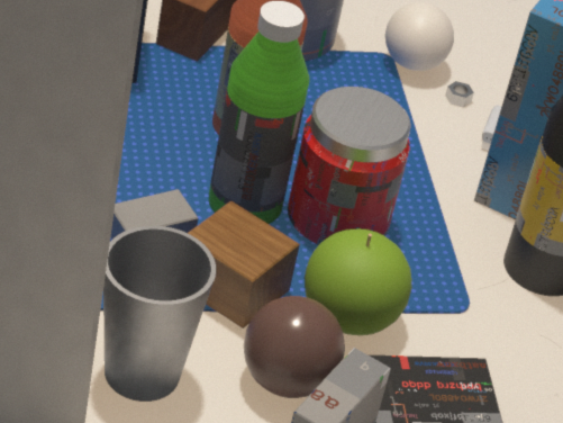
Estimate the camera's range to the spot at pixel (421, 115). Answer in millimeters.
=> 1484 millimetres.
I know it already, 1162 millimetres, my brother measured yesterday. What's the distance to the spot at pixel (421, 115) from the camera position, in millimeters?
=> 1162 millimetres.
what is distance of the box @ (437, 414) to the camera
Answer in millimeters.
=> 940 millimetres.
